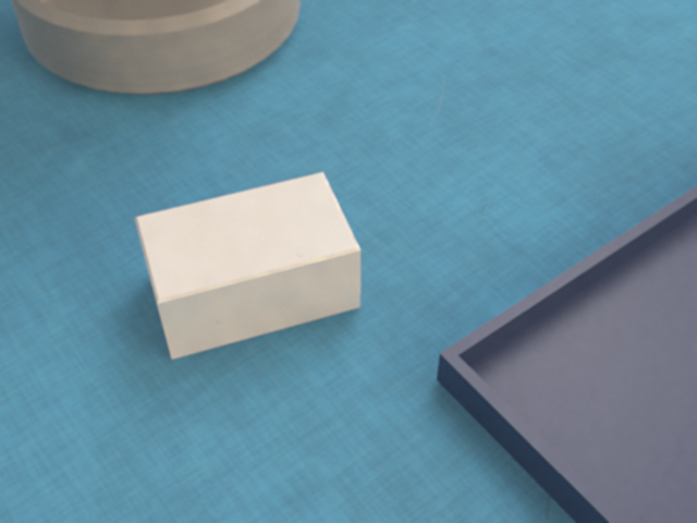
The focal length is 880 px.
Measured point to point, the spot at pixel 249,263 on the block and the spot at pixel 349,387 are 4.8 cm apart.
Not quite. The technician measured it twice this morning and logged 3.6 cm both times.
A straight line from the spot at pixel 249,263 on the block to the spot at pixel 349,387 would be 3.6 cm long.
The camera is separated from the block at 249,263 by 19.5 cm.
